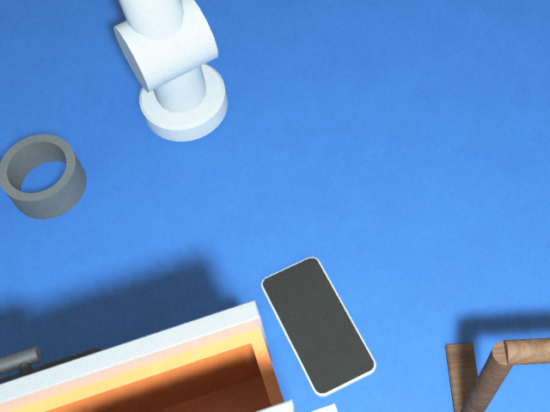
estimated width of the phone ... 7.5 centimeters
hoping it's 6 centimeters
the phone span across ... 7.5 centimeters
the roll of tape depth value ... 102.2 centimeters
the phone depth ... 88.8 centimeters
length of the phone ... 15.6 centimeters
